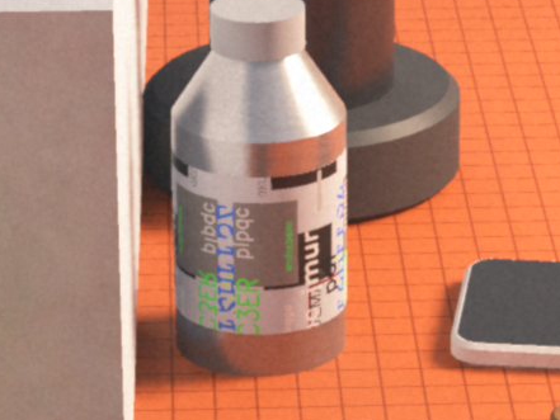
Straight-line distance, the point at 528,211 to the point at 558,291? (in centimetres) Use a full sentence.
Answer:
The straight-line distance between the point at 528,211 and the point at 558,291 is 8.9 cm.
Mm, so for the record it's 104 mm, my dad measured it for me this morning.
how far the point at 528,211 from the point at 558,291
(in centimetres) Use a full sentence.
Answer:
The vector from the point at 528,211 to the point at 558,291 has a length of 10.4 cm.
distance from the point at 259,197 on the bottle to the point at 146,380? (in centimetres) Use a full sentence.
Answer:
The 3D distance between the point at 259,197 on the bottle and the point at 146,380 comes to 8.5 cm.
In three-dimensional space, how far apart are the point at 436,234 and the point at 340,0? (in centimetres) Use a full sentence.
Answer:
The 3D distance between the point at 436,234 and the point at 340,0 comes to 10.3 cm.
